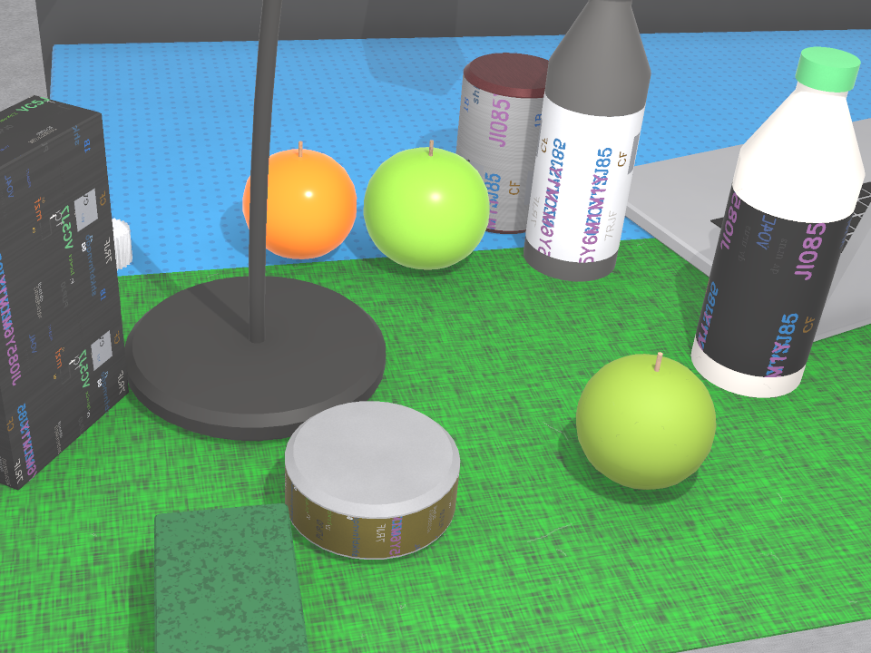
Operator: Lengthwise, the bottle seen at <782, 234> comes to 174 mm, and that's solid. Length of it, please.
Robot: 174 mm
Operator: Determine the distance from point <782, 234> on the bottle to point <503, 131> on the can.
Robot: Around 195 mm
